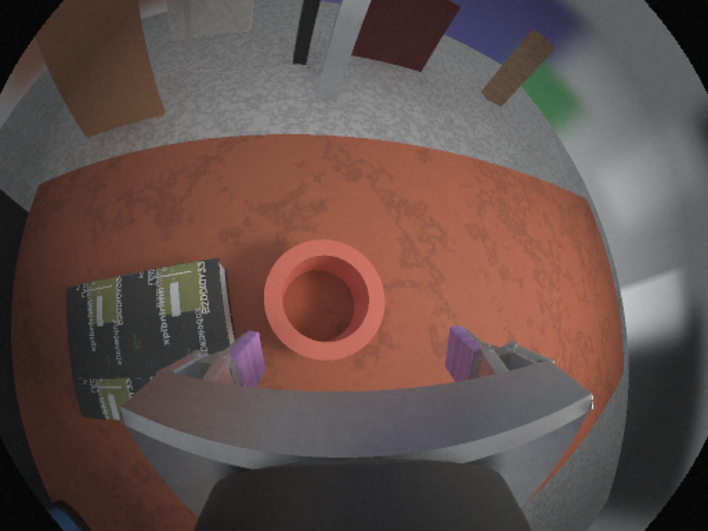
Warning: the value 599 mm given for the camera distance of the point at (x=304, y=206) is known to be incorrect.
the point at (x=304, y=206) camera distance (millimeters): 279
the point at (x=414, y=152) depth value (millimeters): 361
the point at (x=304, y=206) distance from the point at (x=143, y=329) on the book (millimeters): 221
